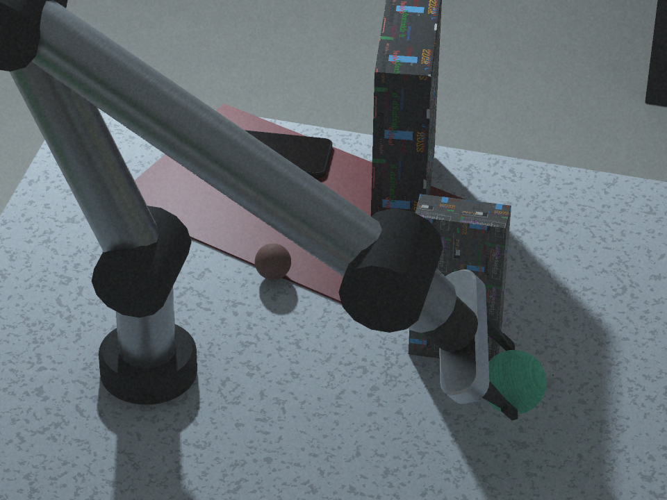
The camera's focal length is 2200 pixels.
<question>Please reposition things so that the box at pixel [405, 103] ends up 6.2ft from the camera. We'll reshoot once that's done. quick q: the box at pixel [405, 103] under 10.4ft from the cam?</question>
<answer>yes</answer>
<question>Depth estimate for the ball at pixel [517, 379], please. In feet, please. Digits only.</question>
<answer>7</answer>
